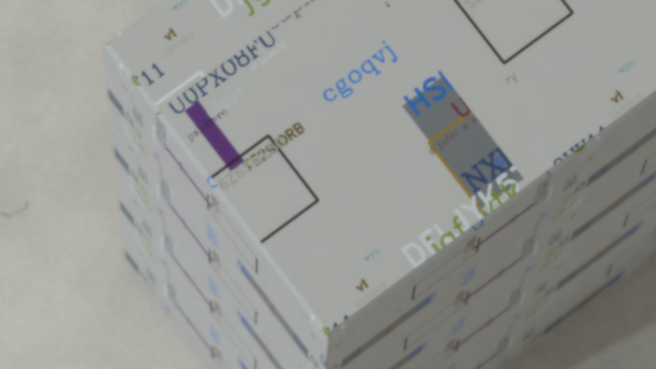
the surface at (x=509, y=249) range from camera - 104.3 cm
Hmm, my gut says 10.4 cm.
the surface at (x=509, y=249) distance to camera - 104.3 cm
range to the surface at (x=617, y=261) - 116.3 cm
